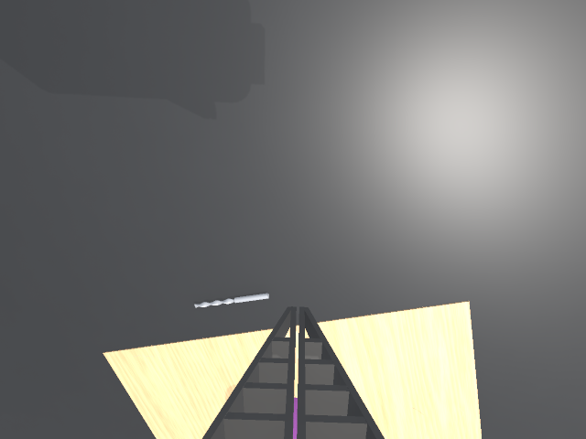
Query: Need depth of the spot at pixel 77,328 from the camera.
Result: approx. 0.289 m
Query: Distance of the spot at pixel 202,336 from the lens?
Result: approx. 0.278 m
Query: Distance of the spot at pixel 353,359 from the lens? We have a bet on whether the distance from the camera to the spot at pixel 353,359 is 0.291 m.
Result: approx. 0.272 m
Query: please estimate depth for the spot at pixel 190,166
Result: approx. 0.22 m
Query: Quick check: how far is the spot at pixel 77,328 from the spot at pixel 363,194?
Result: approx. 0.245 m
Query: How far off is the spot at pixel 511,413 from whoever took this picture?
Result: approx. 0.28 m
